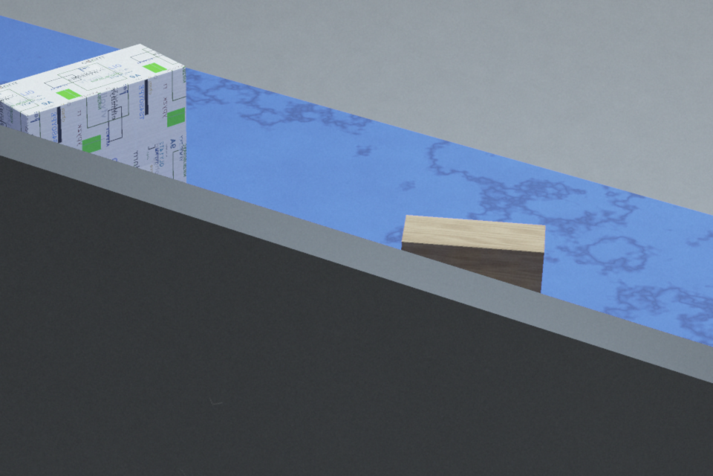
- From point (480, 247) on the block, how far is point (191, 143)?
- ~82.7 centimeters
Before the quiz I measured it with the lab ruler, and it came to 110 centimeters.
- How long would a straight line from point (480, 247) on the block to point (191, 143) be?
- 110 centimeters
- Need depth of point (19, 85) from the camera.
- ~217.1 centimeters
